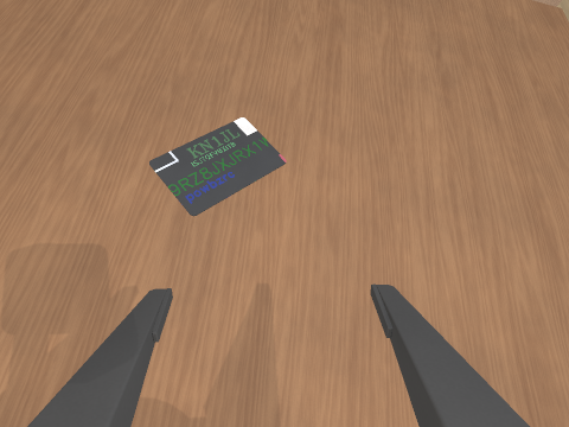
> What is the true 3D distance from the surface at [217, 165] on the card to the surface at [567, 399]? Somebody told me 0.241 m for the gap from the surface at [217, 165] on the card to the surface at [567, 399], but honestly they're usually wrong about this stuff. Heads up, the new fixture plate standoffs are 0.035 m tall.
0.268 m
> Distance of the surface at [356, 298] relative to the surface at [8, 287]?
0.201 m
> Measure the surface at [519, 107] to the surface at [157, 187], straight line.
0.356 m
